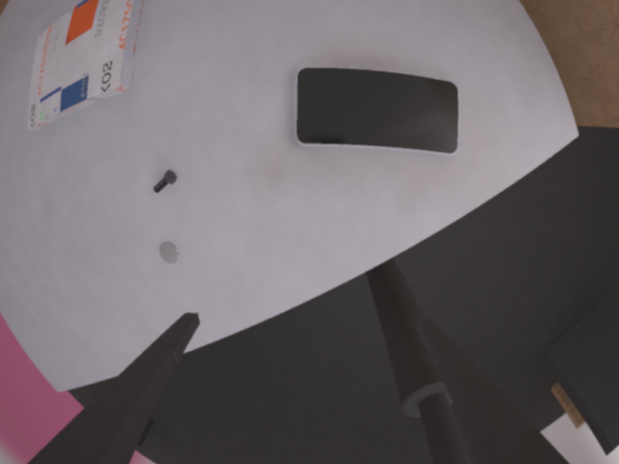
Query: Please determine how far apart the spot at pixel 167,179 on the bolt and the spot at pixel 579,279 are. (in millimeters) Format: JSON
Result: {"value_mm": 2086}
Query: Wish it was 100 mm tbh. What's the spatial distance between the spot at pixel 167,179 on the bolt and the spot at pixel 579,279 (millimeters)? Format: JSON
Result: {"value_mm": 2086}
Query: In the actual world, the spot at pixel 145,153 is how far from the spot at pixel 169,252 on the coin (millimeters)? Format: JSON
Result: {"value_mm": 107}
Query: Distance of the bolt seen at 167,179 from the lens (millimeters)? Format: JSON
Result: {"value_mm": 208}
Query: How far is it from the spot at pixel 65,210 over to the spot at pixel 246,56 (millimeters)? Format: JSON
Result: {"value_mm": 320}
